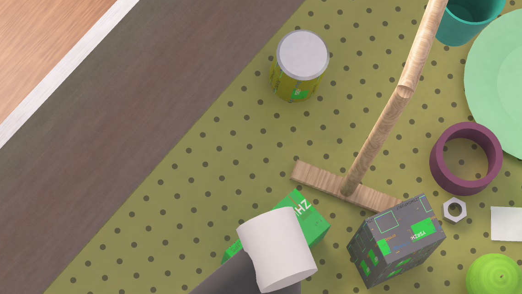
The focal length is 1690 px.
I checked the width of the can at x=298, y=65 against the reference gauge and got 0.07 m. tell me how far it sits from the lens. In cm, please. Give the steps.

Actual size ≈ 7.0 cm (as stated)
Edges: (274, 55), (322, 76)
Size in pixels = √((322 - 274)² + (76 - 55)²) = 52 px
Distance from the camera = focal length · actual size / size in pixels = 1690 · 7.0 / 52 = 227.5 cm
